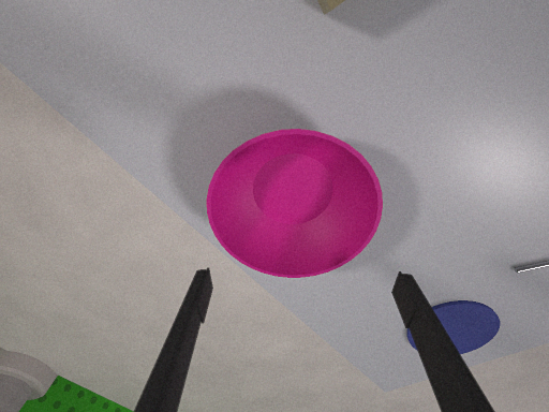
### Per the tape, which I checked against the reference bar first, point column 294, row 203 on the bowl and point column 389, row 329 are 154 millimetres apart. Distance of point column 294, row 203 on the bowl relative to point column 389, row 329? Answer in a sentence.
I'll go with the given 154 millimetres.

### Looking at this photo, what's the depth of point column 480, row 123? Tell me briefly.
145 millimetres from the camera.

